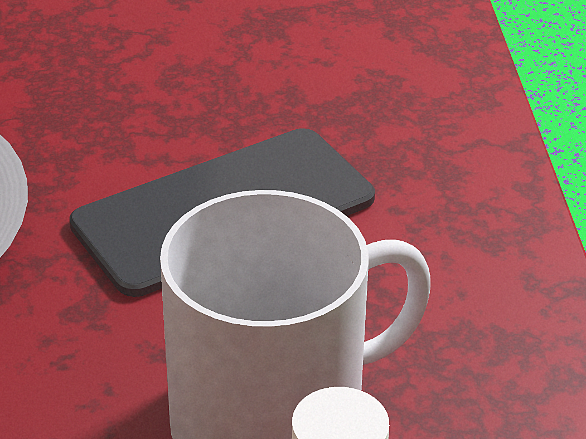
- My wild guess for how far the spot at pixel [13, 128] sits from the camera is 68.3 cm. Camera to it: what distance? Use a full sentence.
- The depth at the spot at pixel [13, 128] is 86.6 cm.
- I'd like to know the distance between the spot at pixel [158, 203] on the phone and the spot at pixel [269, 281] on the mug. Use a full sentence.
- A string stretched from the spot at pixel [158, 203] on the phone to the spot at pixel [269, 281] on the mug would measure 12.7 cm.
